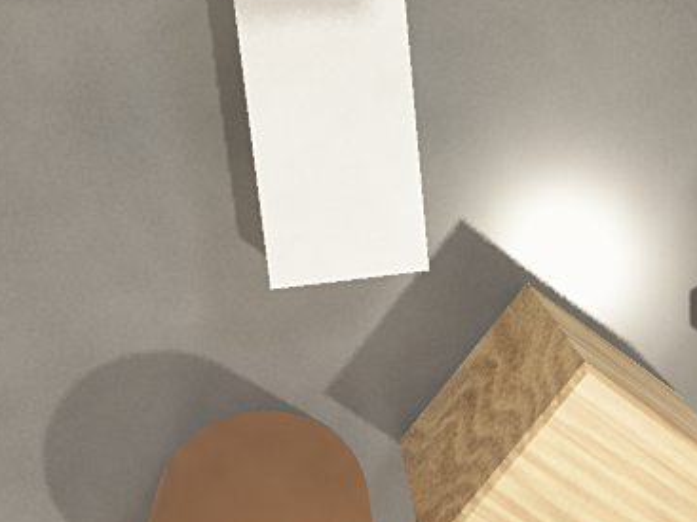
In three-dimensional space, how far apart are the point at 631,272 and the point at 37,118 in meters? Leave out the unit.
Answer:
0.145
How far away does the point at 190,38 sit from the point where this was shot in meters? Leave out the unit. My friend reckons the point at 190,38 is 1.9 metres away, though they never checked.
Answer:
0.214
